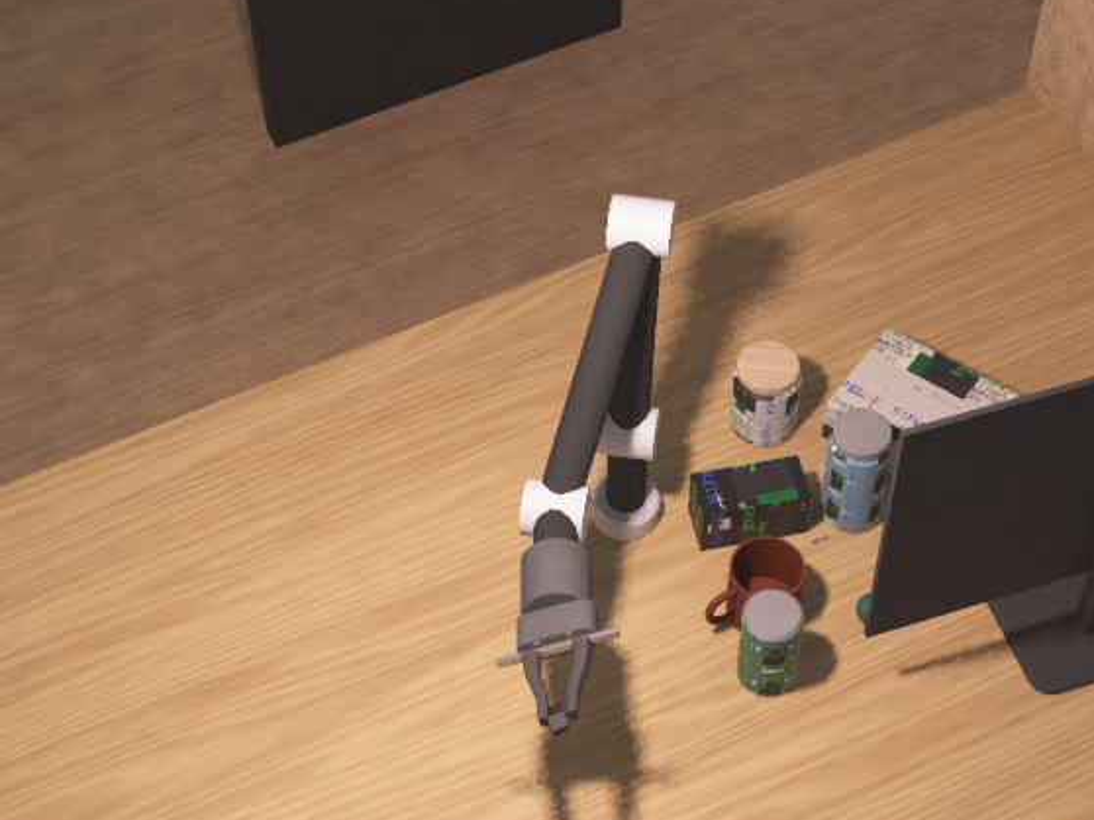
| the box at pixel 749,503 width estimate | 0.08 m |
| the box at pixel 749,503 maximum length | 0.14 m |
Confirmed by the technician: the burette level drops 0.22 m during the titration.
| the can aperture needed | 0.06 m |
